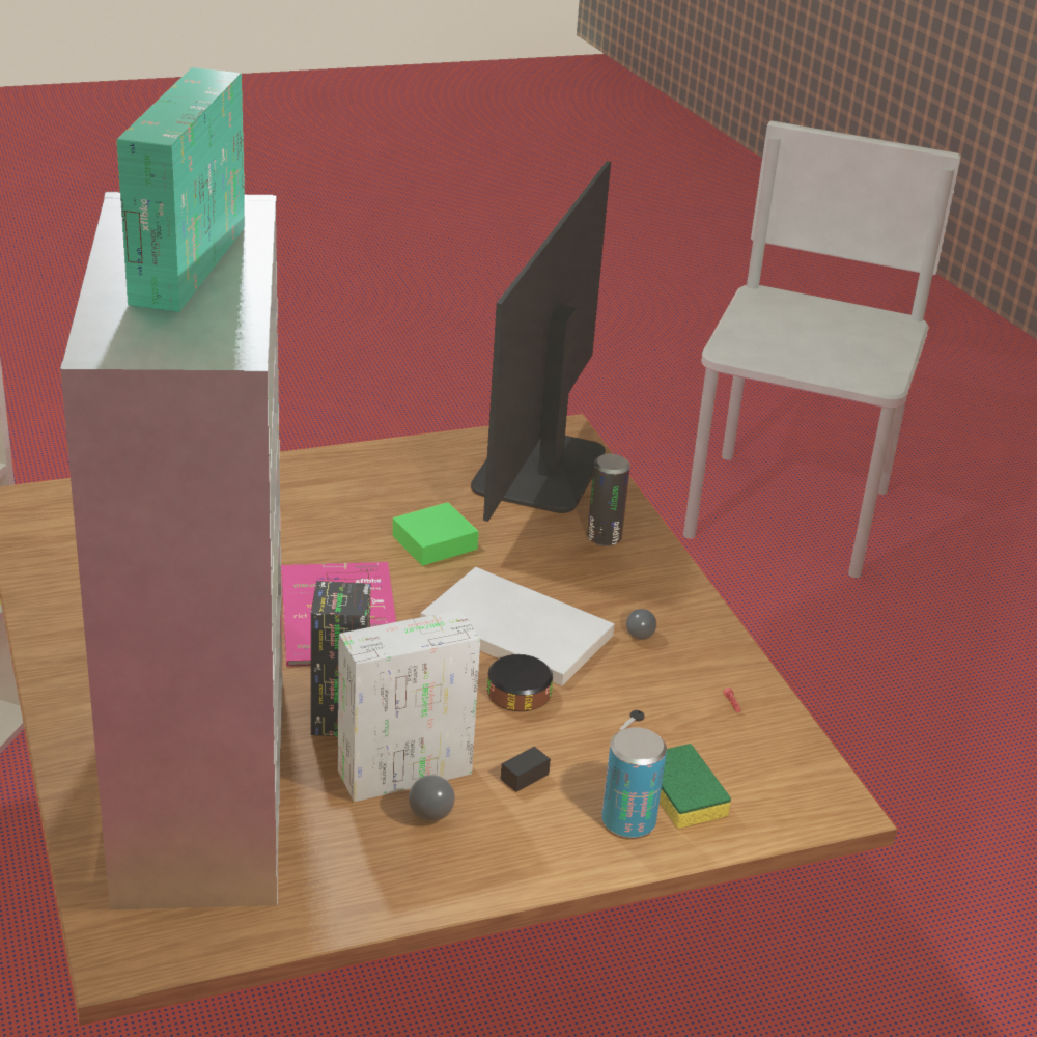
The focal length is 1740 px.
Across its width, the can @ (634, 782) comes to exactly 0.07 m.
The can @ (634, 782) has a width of 0.07 m.
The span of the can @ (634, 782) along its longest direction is 0.14 m.
